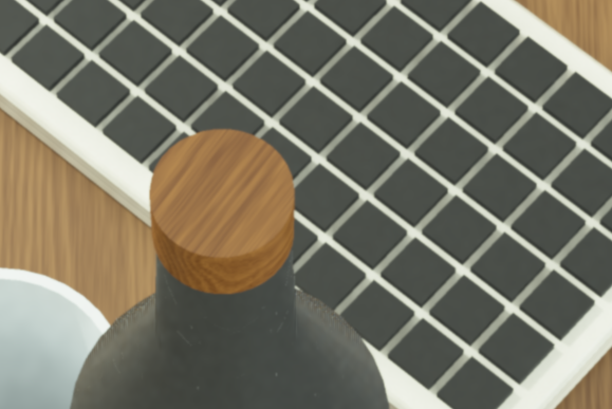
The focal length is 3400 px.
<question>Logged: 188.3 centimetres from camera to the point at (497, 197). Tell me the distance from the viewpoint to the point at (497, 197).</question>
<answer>188.3 centimetres</answer>
